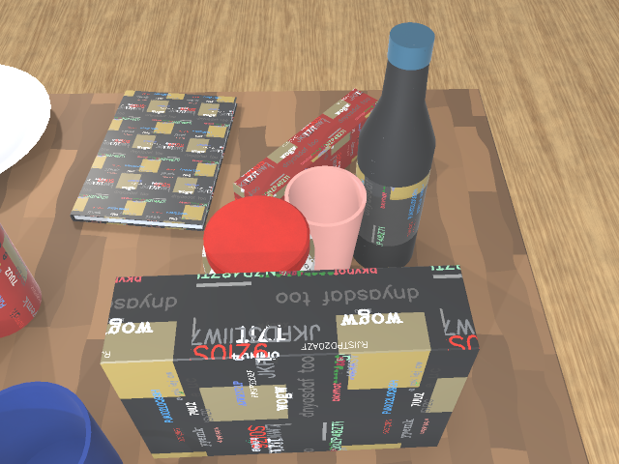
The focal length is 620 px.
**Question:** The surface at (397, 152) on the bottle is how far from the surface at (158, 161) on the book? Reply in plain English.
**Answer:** Taking depth into account, the surface at (158, 161) on the book and the surface at (397, 152) on the bottle are 29.4 centimeters apart.

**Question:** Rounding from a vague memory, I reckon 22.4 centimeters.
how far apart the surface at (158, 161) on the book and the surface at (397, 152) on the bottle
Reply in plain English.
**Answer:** Straight-line distance, the surface at (158, 161) on the book to the surface at (397, 152) on the bottle: 29.4 centimeters.

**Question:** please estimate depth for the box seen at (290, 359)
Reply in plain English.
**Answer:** The camera depth at the box seen at (290, 359) is 35.3 centimeters.

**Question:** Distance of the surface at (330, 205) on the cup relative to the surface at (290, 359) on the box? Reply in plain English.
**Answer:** As the crow flies, the surface at (290, 359) on the box to the surface at (330, 205) on the cup is 21.2 centimeters.

